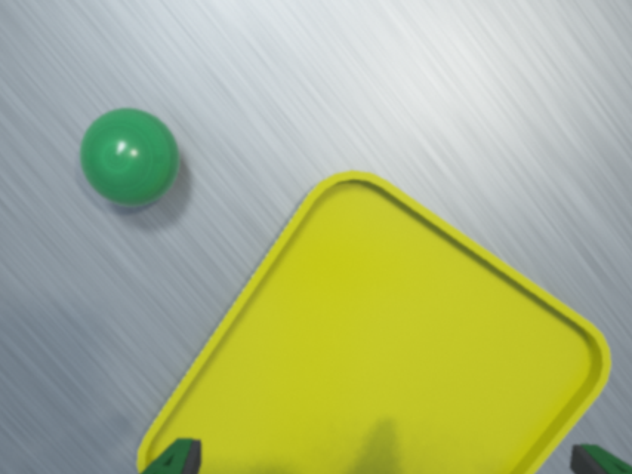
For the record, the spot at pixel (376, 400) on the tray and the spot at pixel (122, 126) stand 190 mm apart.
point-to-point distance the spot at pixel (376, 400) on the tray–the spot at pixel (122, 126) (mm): 190
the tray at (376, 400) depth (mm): 329
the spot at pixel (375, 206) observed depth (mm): 317
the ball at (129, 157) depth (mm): 270
